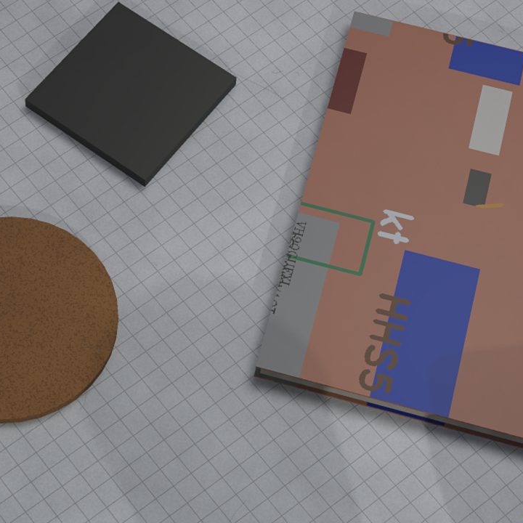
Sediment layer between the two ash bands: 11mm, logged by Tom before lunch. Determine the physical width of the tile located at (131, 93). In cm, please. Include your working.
Depth ~ 66.1 cm
Edge pixels: (70, 51), (192, 133)
Apparent size = sqrt((192 - 70)**2 + (133 - 51)**2) = 147 px
Focal length ~ 1610 px
True size = depth * apparent size / focal length = 66.1 * 147 / 1610 = 6.0 cm
